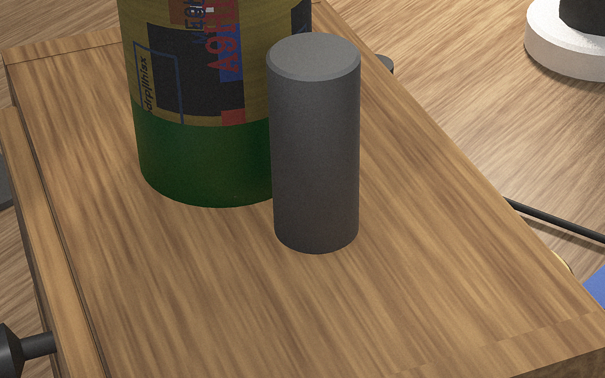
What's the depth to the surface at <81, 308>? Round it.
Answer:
42 centimetres
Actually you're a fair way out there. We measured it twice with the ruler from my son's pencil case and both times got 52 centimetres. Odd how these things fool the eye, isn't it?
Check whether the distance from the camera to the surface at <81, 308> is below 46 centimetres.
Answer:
No
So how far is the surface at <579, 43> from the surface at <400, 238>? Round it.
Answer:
76 centimetres
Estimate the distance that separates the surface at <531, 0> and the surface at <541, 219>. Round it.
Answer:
46 centimetres
